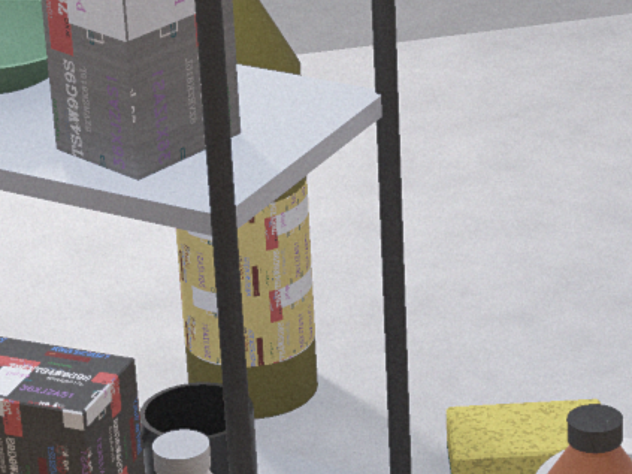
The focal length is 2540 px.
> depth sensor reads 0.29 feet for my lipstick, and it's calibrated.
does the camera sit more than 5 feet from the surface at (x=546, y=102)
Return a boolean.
true
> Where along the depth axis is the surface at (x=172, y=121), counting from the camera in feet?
4.5
